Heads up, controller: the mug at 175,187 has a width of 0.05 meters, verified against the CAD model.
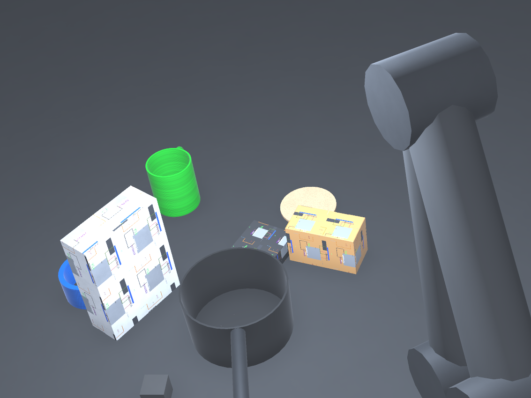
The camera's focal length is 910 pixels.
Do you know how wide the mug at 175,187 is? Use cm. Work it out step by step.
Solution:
Real span = 5.0 cm, as given
No estimate is needed, so the answer is 5.0 cm.
